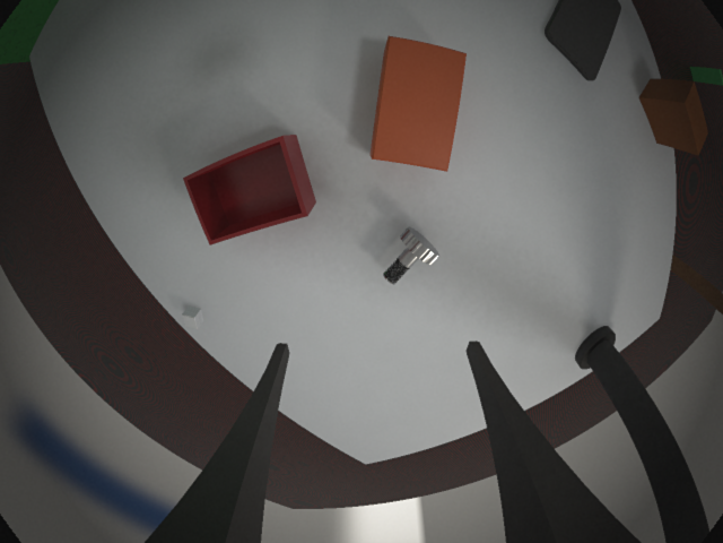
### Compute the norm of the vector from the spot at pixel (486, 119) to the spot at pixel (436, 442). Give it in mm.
572 mm

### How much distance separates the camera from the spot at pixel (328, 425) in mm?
432 mm

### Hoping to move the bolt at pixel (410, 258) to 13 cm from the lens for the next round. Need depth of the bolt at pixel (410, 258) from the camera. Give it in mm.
239 mm

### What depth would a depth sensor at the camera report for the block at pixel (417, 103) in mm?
162 mm

